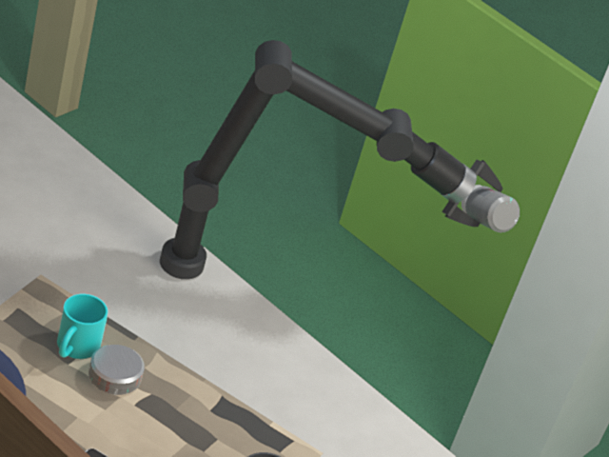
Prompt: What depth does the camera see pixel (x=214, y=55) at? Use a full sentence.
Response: The scene depth at pixel (x=214, y=55) is 512 cm.

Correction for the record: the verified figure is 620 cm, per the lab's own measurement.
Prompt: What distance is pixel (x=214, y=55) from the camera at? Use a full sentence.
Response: Seen from the camera, pixel (x=214, y=55) lies at a depth of 620 cm.

